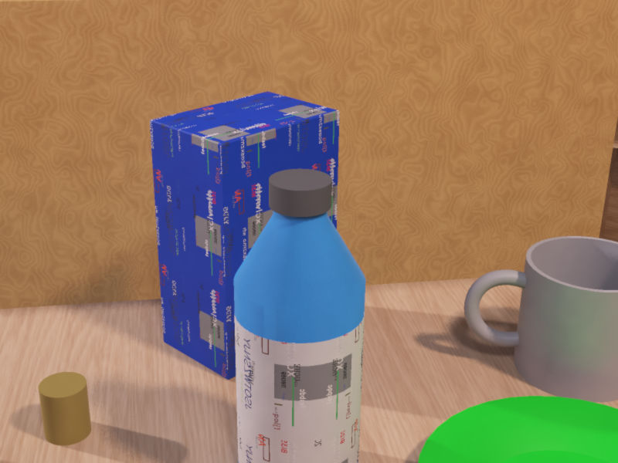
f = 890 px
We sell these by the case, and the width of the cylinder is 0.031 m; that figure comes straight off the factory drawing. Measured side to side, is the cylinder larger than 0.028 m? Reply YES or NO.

YES

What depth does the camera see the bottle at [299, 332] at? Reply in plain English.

Depth: 0.499 m.

